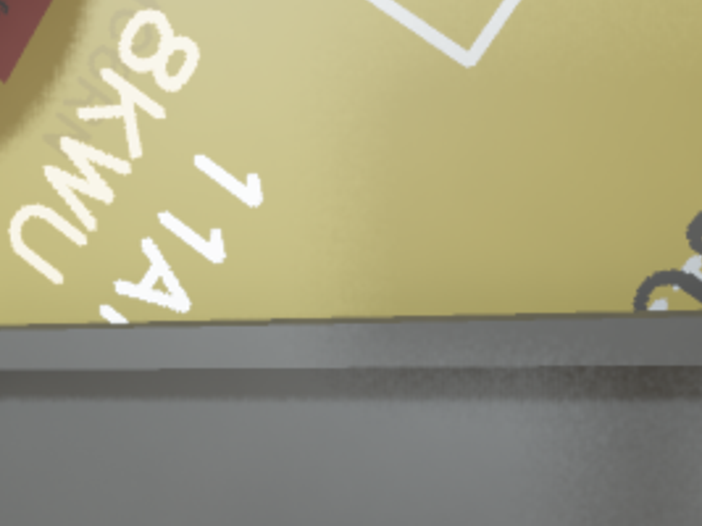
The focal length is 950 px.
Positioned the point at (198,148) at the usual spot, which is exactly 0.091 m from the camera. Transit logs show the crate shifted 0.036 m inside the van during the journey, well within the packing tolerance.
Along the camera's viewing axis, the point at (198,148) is 0.091 m out.
